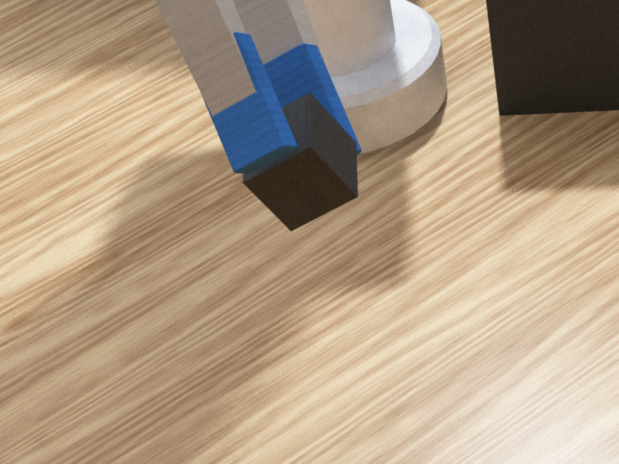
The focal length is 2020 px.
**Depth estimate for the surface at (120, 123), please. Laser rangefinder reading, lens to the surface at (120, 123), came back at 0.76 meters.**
0.76 meters

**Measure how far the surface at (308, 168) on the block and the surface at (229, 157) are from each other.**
0.017 meters

